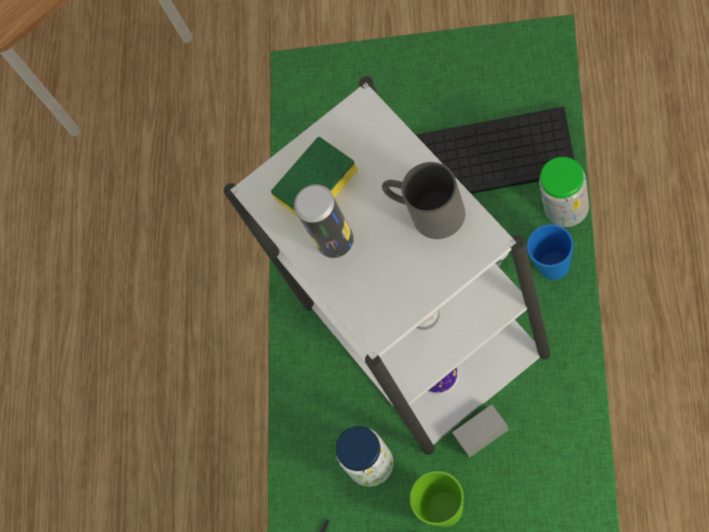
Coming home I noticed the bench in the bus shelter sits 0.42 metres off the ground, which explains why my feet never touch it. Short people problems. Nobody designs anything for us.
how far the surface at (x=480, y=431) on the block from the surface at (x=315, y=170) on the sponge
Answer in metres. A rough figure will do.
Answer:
0.6
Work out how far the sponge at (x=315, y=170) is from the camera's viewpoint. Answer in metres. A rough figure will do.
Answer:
1.9
